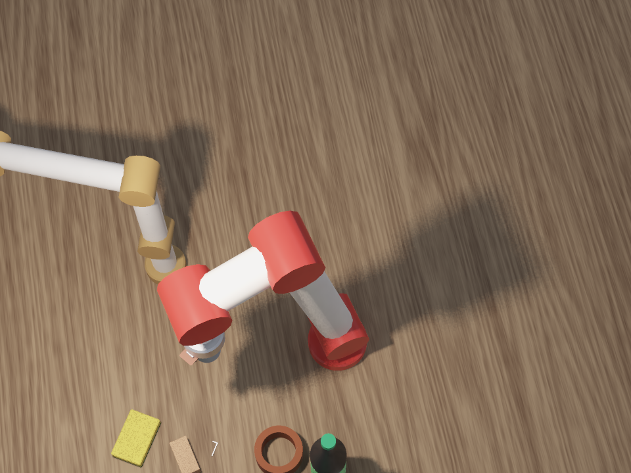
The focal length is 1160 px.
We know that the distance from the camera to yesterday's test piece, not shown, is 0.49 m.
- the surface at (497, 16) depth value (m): 3.06
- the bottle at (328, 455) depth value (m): 2.35
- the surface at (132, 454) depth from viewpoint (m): 2.58
